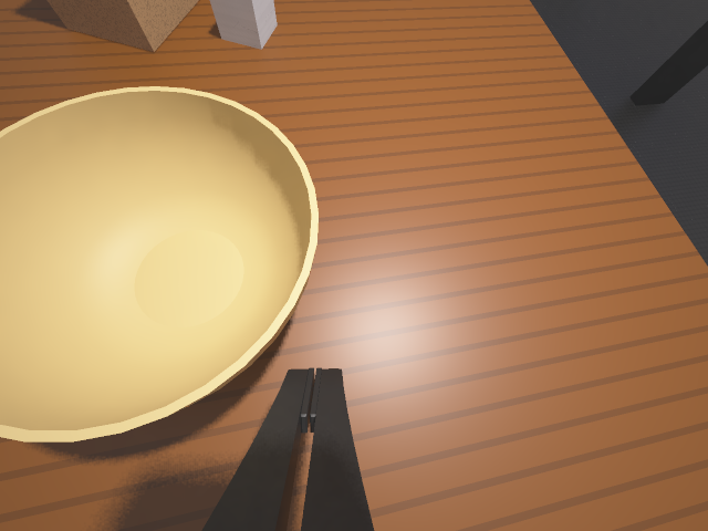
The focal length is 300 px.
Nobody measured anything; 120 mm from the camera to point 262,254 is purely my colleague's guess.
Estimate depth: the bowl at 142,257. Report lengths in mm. 175 mm
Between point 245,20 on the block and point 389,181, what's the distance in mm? 177 mm
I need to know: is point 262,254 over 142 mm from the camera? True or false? true
